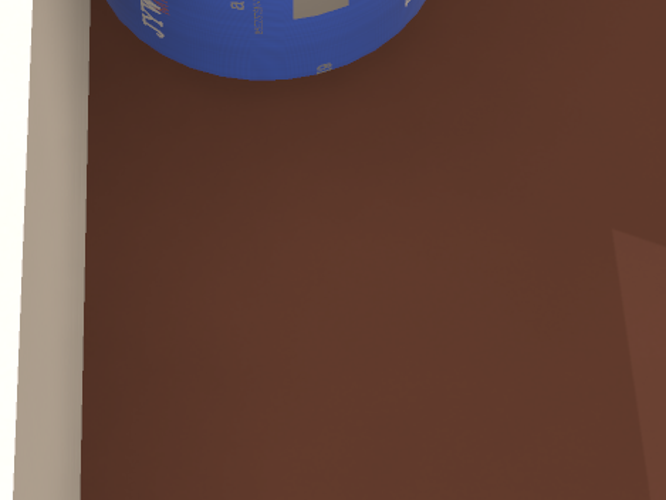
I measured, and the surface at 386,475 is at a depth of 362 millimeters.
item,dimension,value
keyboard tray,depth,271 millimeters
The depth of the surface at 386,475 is 362 millimeters.
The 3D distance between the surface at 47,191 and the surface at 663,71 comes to 145 millimeters.
